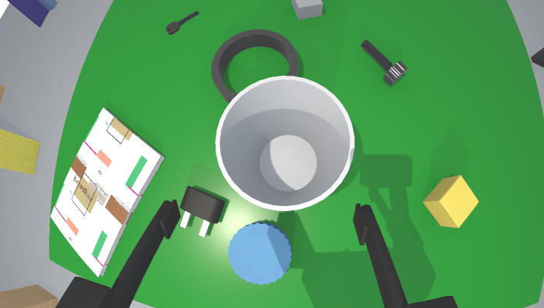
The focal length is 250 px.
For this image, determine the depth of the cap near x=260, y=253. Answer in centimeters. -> ~21.7 centimetres
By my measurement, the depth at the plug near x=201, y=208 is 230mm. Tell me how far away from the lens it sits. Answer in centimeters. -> 23 centimetres
